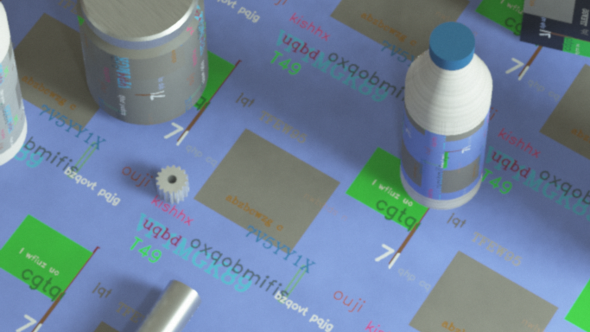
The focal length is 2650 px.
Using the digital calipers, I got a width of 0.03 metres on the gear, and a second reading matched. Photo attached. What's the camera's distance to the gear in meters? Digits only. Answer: 2.56
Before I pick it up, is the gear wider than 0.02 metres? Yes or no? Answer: Yes.
